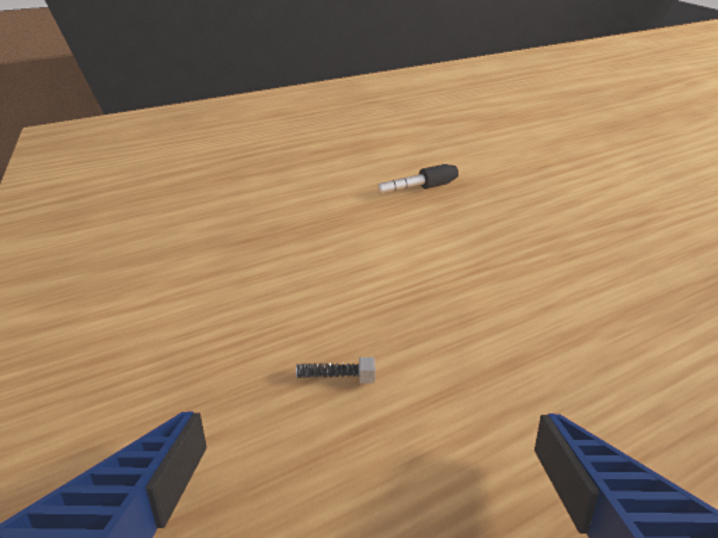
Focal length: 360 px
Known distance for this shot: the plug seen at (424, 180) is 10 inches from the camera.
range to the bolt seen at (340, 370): 6 inches
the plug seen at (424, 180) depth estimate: 10 inches
